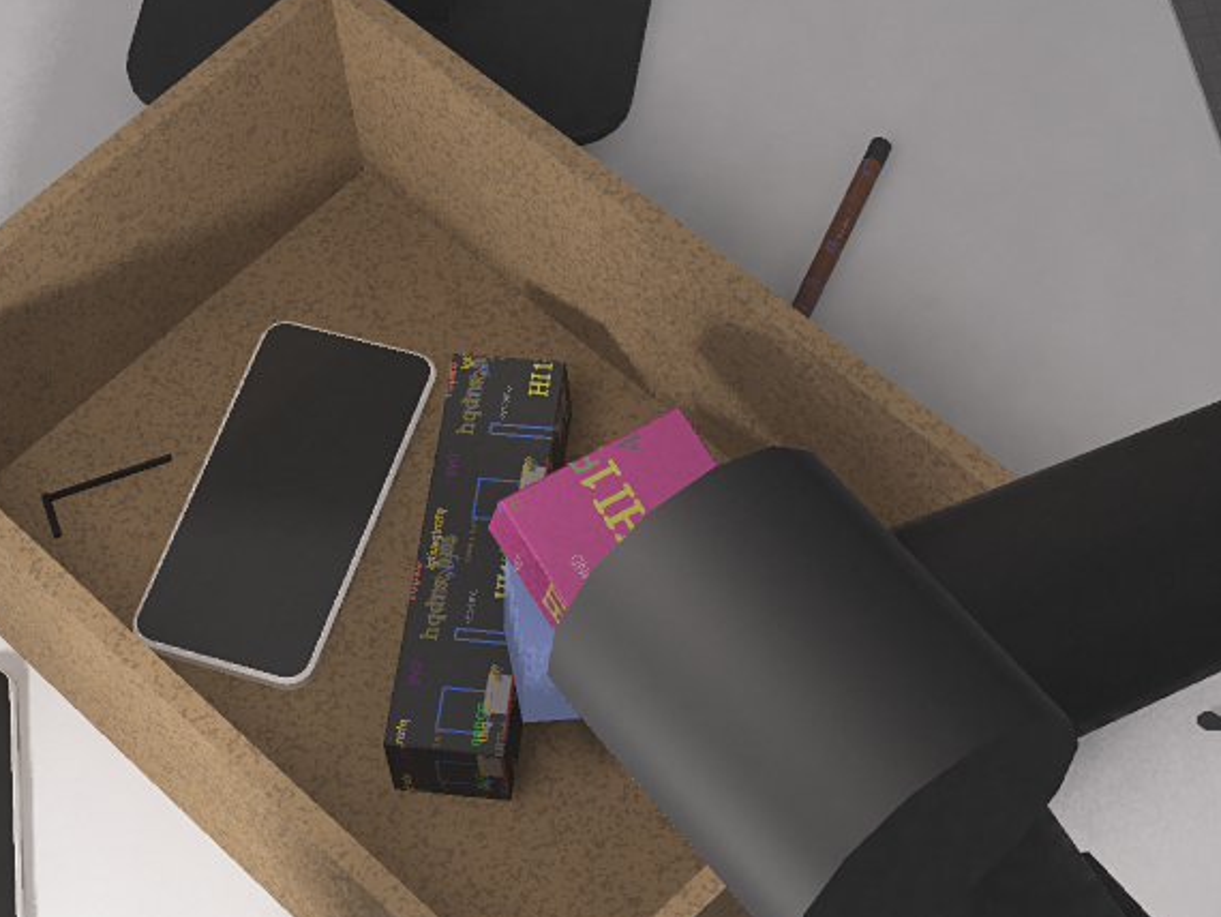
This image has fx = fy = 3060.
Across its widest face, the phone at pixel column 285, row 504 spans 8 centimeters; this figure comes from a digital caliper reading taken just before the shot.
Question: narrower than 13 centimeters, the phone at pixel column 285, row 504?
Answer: Yes

